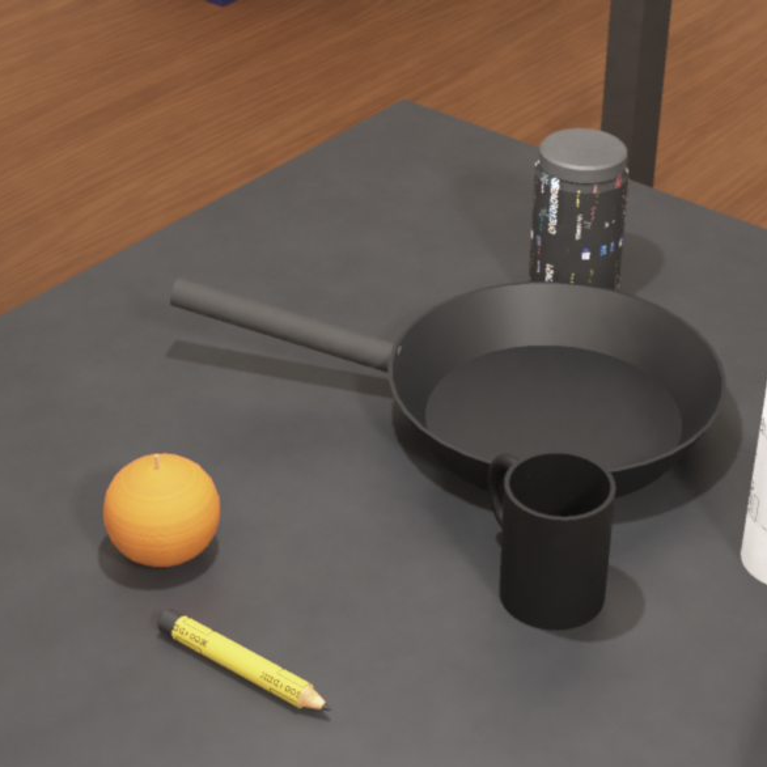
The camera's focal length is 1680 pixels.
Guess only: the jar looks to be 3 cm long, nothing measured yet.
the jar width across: 7 cm
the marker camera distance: 99 cm
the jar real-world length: 12 cm
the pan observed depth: 126 cm
